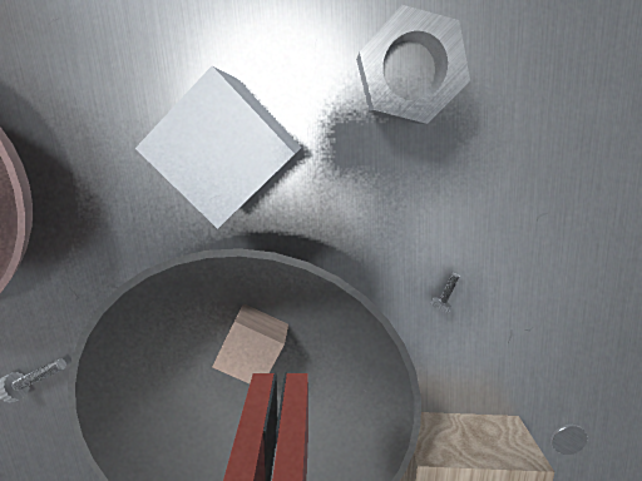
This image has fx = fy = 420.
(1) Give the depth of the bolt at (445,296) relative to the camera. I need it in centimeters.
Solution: about 20cm
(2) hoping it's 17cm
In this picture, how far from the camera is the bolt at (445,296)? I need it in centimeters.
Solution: about 20cm
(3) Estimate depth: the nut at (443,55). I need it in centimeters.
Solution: about 16cm
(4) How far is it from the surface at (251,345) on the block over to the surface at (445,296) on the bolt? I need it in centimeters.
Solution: about 9cm
